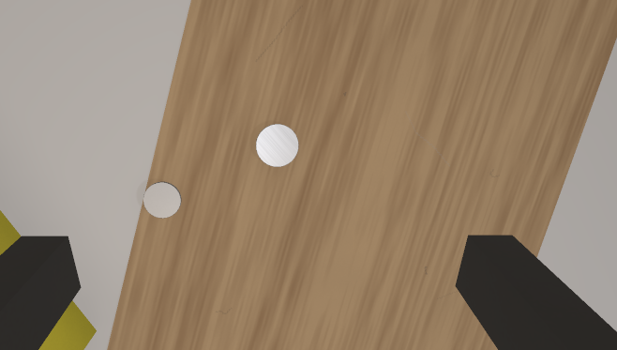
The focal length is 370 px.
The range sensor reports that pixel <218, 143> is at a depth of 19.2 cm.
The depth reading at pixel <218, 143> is 19.2 cm.
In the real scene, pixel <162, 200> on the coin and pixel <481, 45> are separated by 19.3 cm, point to point.
